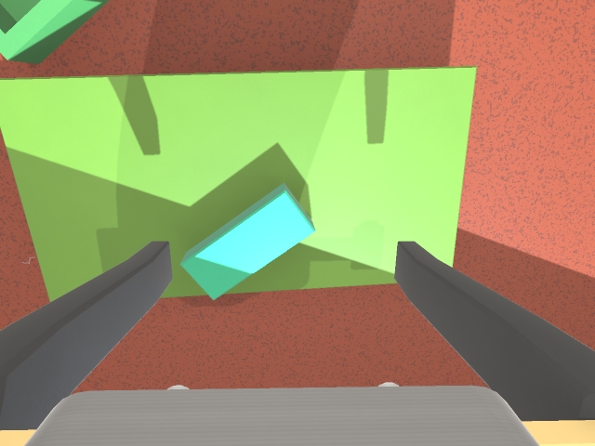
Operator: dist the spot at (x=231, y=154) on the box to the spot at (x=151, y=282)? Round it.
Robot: Close to 8 cm.
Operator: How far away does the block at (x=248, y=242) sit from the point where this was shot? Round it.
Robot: Close to 18 cm.
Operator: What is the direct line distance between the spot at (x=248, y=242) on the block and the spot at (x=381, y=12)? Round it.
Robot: Straight line: 14 cm.
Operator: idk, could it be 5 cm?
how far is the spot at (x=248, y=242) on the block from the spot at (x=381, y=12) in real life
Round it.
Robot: Around 14 cm.
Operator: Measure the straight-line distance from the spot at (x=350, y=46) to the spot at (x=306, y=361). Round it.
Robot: It comes to 21 cm.
